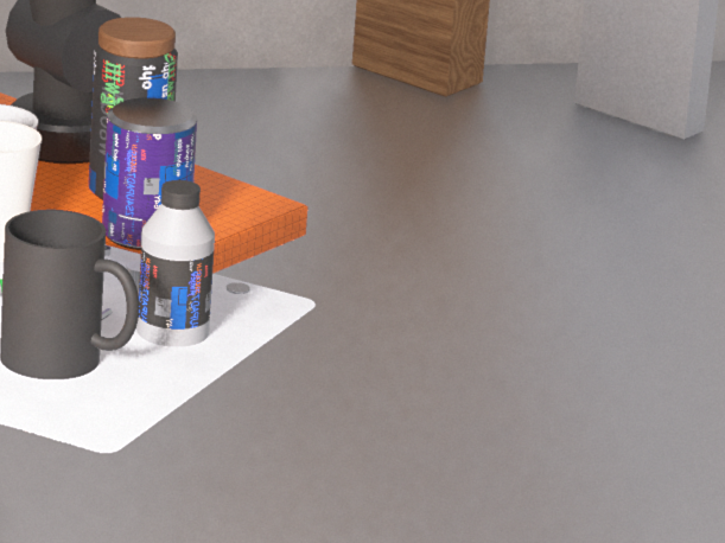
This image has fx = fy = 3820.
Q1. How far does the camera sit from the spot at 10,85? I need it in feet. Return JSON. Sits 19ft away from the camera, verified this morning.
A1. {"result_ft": 19}

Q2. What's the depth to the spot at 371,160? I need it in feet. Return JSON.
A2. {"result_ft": 18.4}

